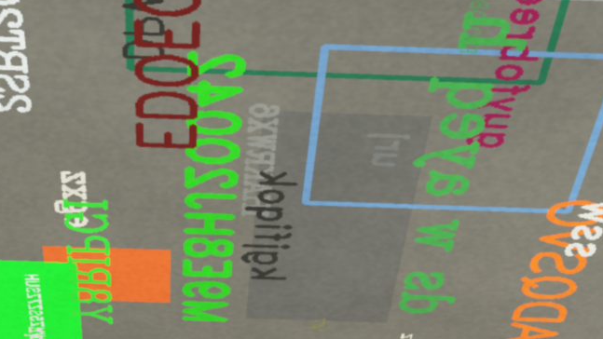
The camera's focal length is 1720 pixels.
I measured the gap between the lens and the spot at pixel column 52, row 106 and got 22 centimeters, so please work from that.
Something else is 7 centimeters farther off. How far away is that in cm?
29 centimeters

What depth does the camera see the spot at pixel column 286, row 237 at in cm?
24.5 centimeters

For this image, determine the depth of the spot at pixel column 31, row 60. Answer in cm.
21.2 centimeters

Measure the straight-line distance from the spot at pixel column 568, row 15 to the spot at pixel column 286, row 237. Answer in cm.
5.9 centimeters

